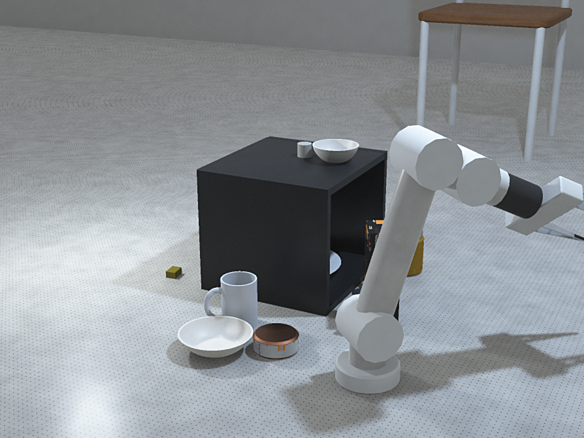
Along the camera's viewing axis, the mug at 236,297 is 1.6 m out.
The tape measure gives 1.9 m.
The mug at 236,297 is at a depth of 1.9 m.
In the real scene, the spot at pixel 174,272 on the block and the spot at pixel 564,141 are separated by 2 m, point to point.
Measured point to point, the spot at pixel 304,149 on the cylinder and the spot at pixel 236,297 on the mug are 0.5 m apart.
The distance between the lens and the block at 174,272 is 2.2 m.
